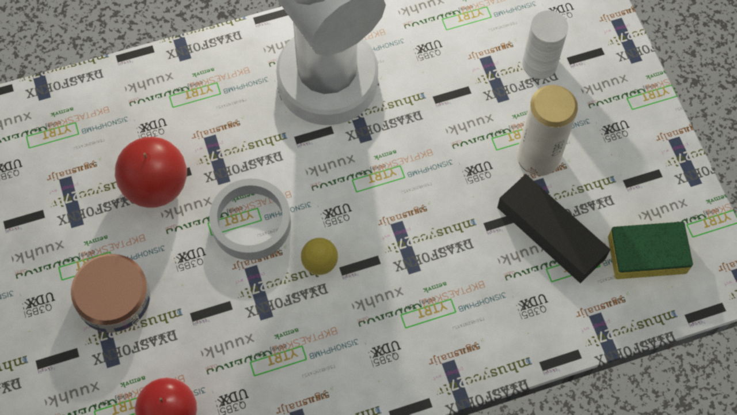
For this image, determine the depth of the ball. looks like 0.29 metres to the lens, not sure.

Around 1.39 metres.

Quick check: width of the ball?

Close to 0.04 metres.

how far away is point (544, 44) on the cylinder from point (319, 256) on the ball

About 0.37 metres apart.

